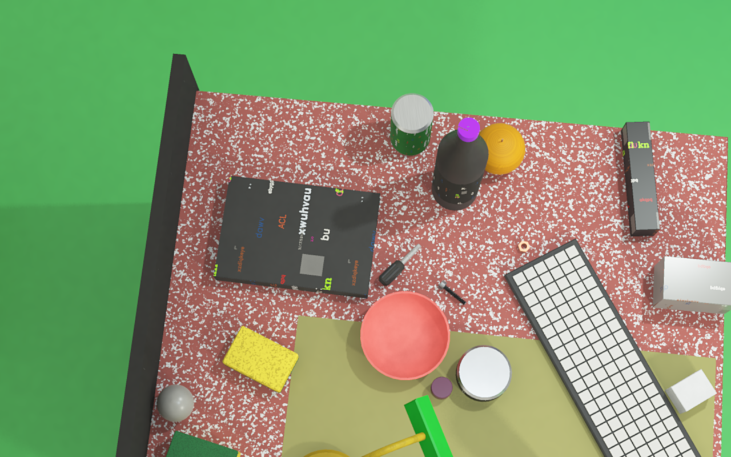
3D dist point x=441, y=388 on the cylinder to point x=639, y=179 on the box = 0.5 m
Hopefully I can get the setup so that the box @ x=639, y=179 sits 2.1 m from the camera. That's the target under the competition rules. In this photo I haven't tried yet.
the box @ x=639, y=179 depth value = 1.9 m
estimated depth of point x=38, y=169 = 2.8 m
